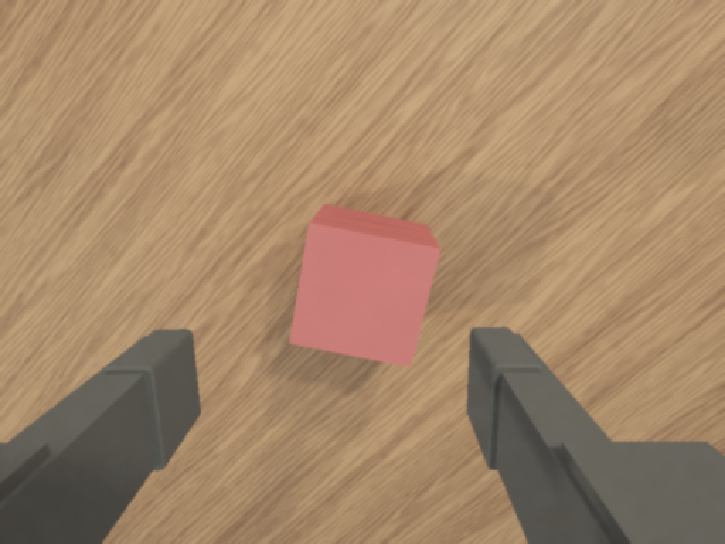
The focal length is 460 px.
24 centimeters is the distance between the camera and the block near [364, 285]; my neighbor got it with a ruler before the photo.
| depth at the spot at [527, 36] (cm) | 26.6 |
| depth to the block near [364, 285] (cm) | 24 |
